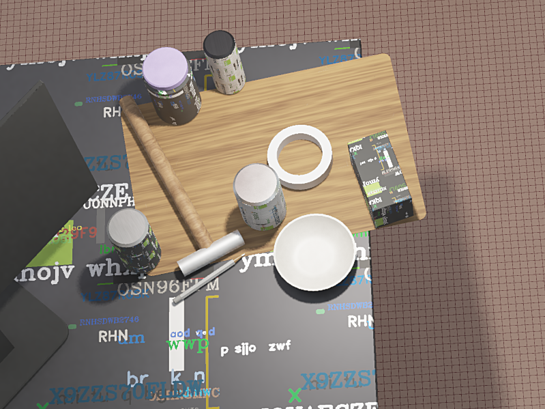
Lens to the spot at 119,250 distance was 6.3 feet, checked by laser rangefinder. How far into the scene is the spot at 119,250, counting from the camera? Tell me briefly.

It's 6.3 feet.

